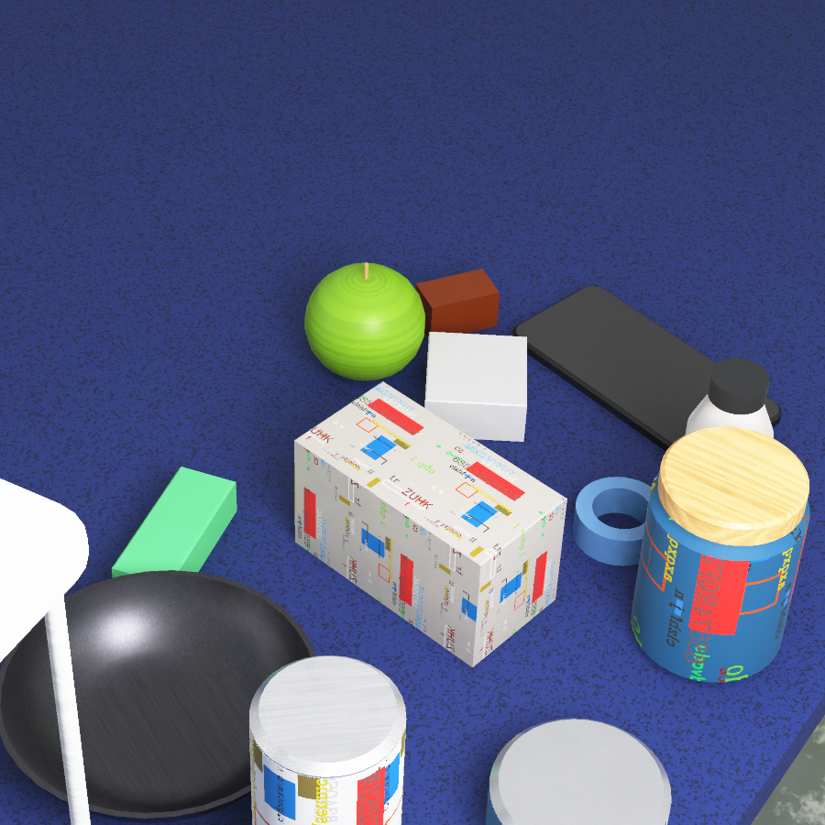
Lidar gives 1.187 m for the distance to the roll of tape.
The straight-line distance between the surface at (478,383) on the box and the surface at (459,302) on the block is 0.086 m.
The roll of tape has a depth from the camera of 1.187 m.
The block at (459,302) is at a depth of 1.334 m.
